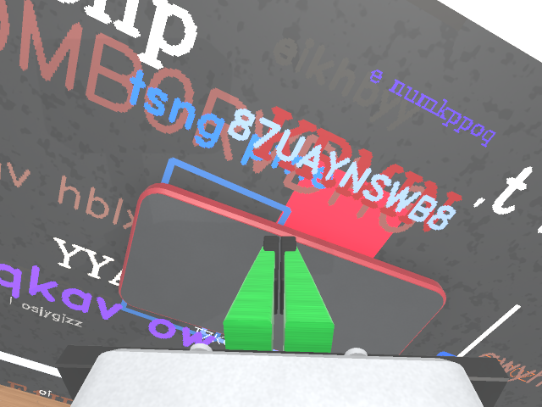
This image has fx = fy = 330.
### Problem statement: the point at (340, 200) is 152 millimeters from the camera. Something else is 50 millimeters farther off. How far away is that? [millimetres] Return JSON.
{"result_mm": 202}

